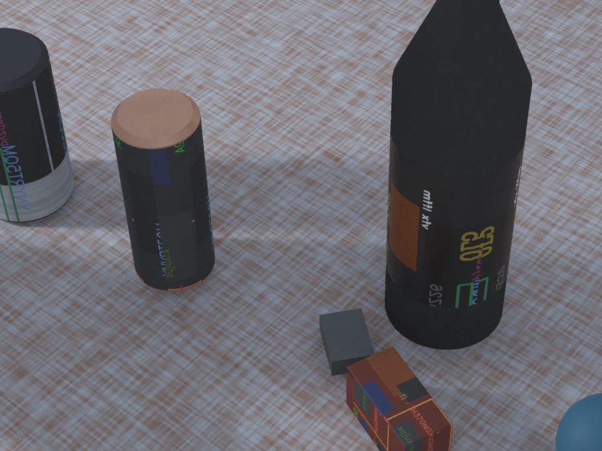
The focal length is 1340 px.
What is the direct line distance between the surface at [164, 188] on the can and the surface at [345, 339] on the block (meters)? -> 0.144 metres
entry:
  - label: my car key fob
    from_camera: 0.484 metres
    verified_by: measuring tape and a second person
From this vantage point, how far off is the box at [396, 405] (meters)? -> 0.757 metres
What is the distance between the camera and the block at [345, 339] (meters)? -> 0.822 metres
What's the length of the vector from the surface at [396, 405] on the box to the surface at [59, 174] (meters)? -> 0.296 metres
